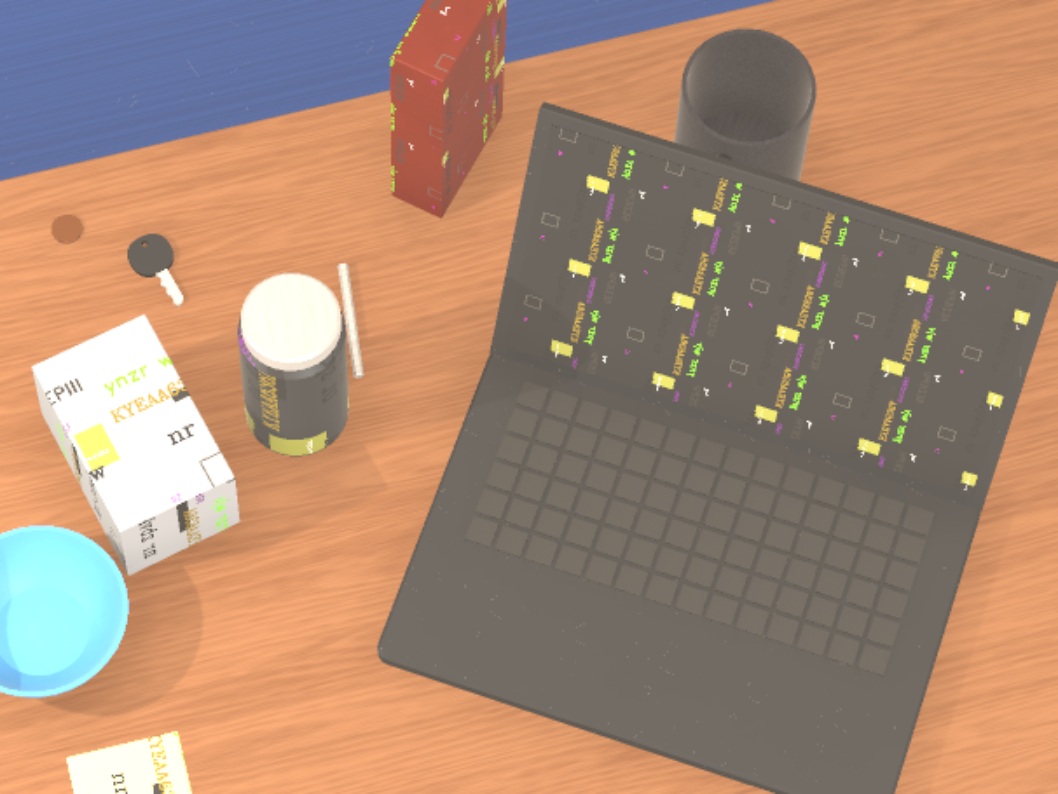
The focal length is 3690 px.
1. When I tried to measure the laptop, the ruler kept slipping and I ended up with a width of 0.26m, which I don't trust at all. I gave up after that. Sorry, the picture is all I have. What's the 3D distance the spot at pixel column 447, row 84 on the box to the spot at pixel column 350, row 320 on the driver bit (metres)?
Approximately 0.19m
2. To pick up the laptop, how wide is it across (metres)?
Approximately 0.32m
